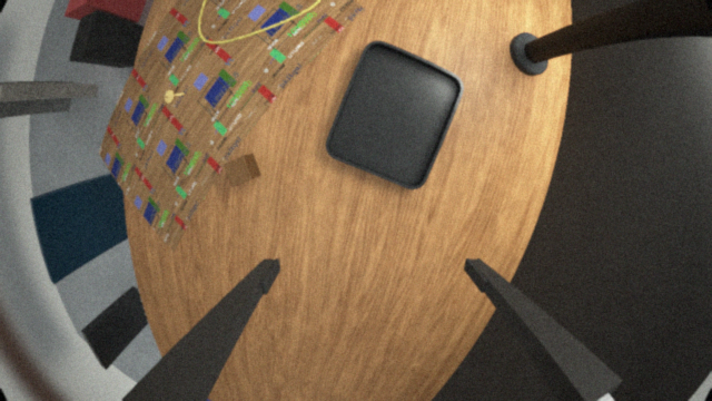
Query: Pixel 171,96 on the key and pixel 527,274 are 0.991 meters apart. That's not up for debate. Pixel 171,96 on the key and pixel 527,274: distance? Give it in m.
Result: Measured in 3D, the distance from pixel 171,96 on the key to pixel 527,274 is 0.991 m.
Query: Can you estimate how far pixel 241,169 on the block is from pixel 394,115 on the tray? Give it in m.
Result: The 3D distance between pixel 394,115 on the tray and pixel 241,169 on the block comes to 0.321 m.
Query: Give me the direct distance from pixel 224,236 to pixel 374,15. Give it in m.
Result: A string stretched from pixel 224,236 to pixel 374,15 would measure 0.61 m.
